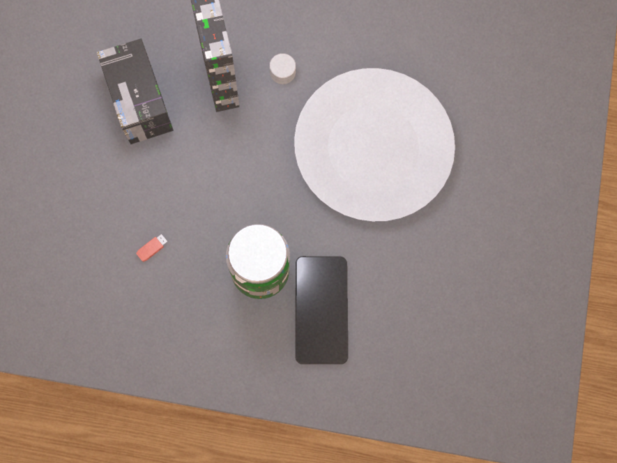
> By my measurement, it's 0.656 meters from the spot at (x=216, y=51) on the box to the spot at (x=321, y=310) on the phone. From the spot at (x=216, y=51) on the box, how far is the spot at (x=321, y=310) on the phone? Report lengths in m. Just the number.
0.656
